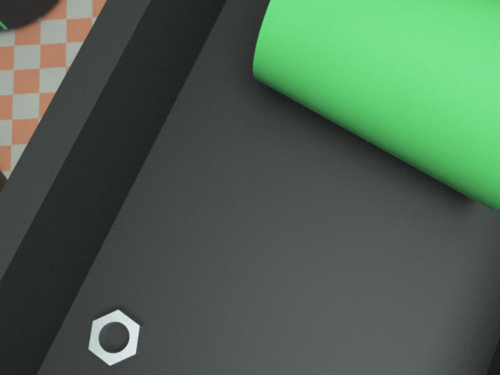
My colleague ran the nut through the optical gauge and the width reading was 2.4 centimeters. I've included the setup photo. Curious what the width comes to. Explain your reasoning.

Physical size: about 2.4 cm, as given
So the width is 2.4 cm.
